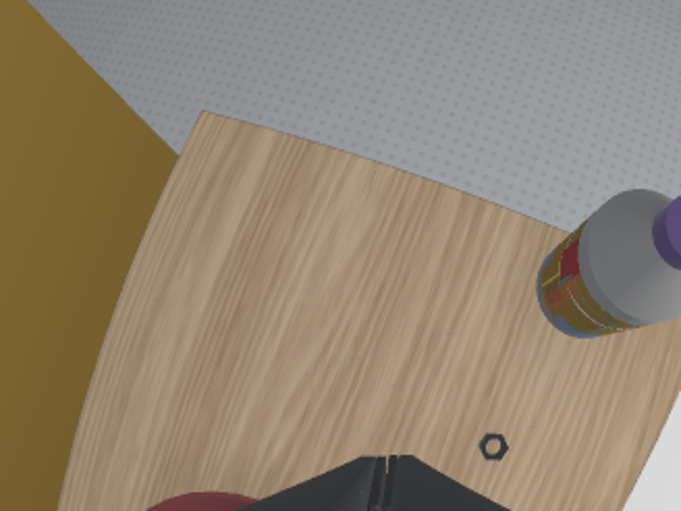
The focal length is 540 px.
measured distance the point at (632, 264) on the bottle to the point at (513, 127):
1.2 metres.
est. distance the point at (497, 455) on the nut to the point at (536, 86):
1.27 metres.
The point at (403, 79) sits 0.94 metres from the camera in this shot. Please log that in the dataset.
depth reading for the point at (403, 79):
0.94 metres.
